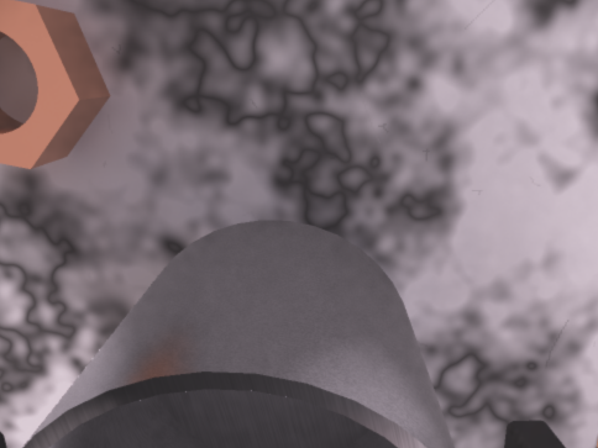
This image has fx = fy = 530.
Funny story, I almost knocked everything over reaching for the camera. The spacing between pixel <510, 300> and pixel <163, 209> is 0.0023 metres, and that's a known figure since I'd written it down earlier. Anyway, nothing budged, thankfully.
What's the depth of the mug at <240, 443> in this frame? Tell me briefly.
Its depth is about 0.175 metres.
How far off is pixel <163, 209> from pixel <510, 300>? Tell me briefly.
About 0.108 metres, going by the photo. Is 0.0023 metres a typo?
